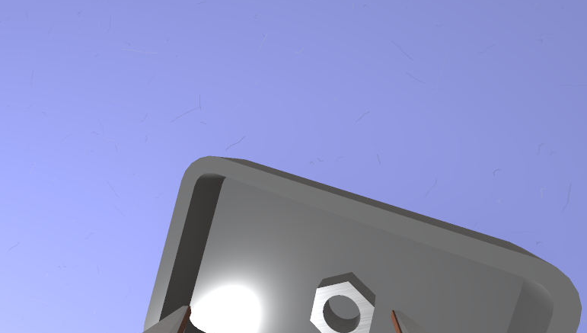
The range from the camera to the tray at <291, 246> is 0.156 metres.
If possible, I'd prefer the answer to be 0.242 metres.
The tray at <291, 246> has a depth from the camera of 0.156 metres.
